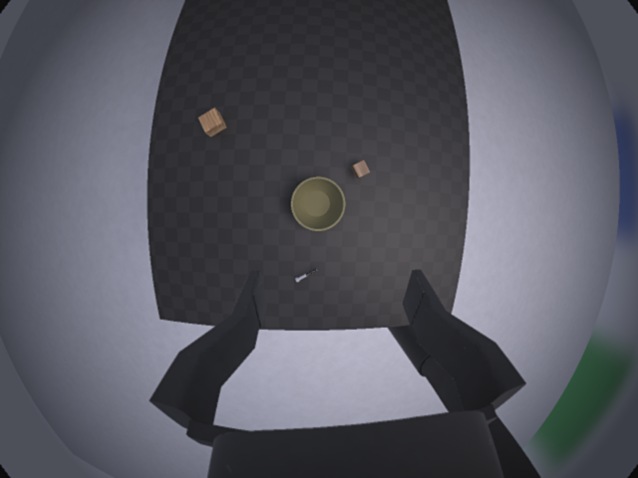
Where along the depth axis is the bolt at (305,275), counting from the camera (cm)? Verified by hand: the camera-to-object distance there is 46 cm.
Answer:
46
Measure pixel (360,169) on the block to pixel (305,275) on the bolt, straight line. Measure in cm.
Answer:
22.2
